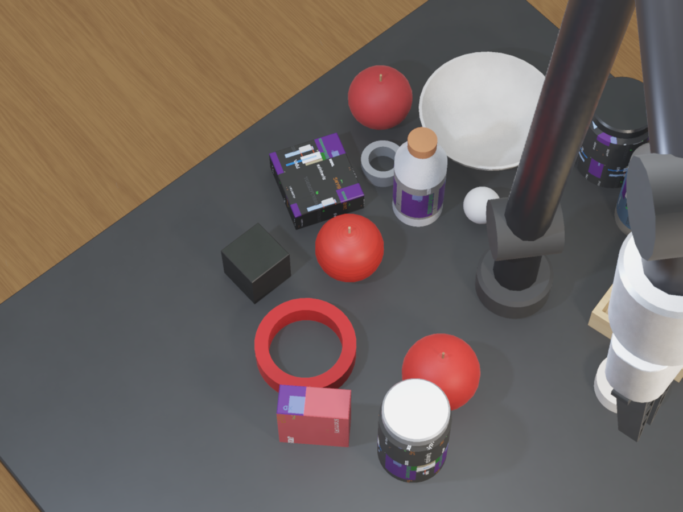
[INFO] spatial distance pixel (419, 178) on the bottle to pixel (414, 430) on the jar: 0.28m
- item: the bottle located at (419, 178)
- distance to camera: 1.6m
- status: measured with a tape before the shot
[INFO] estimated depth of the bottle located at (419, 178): 1.6m
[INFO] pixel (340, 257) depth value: 1.6m
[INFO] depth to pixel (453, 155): 1.71m
